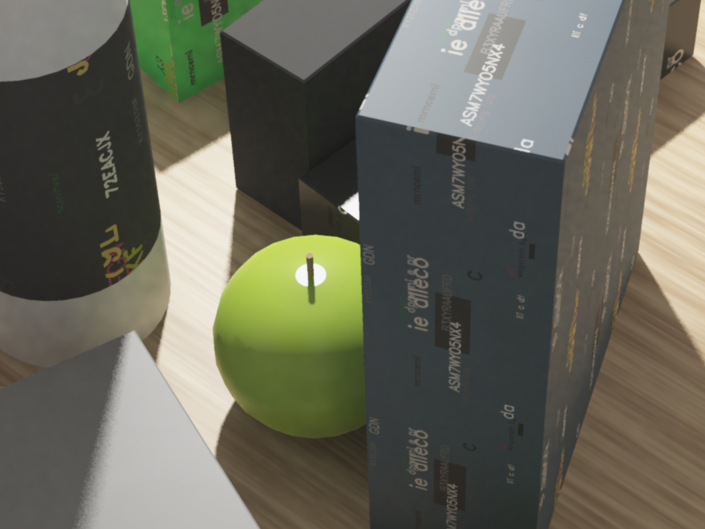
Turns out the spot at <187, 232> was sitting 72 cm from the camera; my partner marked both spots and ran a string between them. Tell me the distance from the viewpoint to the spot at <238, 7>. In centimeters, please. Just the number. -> 75.3
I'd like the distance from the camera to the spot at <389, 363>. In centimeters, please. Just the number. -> 56.1
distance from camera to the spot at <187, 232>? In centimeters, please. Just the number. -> 72
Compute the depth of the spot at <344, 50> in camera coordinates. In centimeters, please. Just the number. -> 66.7
